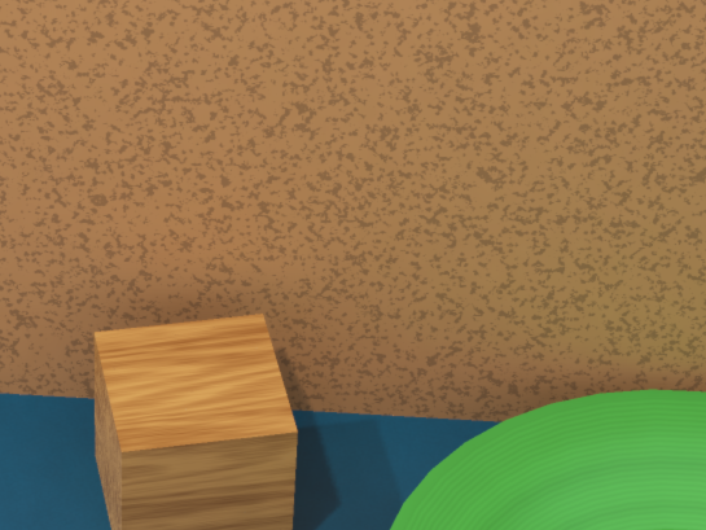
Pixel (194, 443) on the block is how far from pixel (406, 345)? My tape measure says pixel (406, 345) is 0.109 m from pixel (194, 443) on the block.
0.109 m
